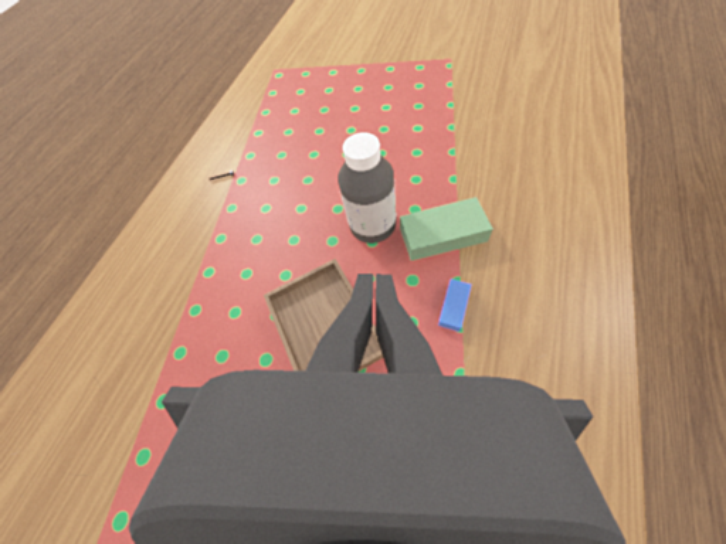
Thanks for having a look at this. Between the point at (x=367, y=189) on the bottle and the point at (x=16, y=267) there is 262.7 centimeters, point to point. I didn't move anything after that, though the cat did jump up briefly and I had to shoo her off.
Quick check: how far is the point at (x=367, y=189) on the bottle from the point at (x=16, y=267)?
I get 262.7 centimeters.
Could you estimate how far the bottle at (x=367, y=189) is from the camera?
34.5 centimeters from the camera.
